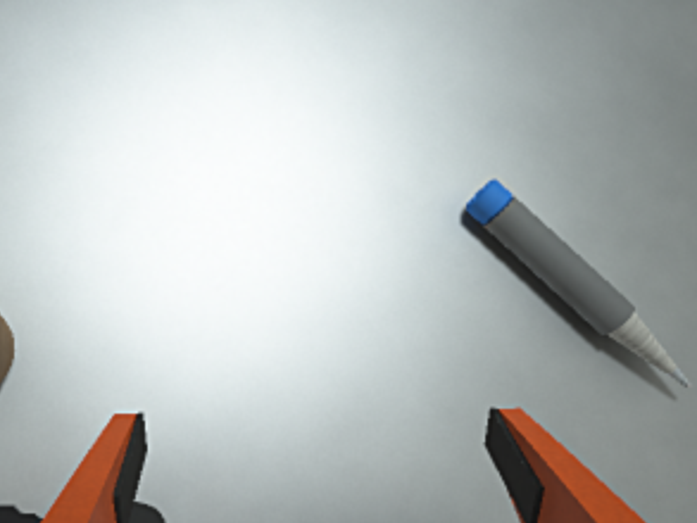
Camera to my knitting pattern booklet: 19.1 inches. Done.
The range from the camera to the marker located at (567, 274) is 8.1 inches.
